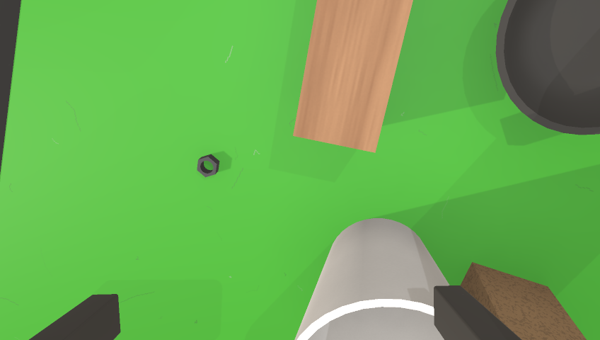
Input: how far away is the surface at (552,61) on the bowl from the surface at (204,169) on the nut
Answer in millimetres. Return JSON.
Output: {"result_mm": 166}
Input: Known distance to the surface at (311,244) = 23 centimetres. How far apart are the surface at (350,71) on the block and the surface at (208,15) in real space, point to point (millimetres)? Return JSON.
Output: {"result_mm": 80}
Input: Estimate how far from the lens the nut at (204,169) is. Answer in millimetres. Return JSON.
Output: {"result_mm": 221}
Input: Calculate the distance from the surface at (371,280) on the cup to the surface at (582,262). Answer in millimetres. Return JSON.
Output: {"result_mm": 131}
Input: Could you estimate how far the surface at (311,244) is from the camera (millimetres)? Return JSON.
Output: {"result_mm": 230}
